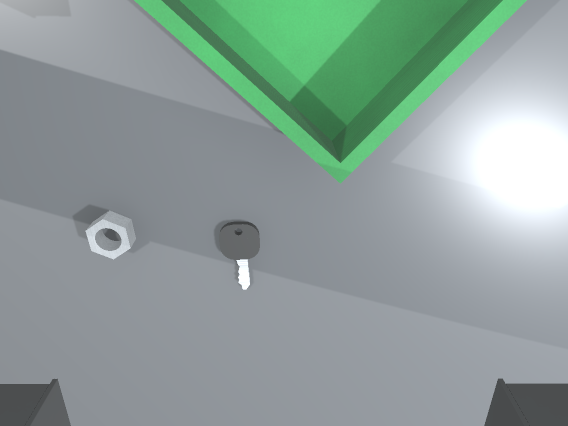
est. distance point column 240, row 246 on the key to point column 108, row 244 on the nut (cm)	6.6
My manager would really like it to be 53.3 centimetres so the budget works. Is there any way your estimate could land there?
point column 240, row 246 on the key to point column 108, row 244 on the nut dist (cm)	6.6
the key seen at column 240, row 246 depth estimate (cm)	23.3
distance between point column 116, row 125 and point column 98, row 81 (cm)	2
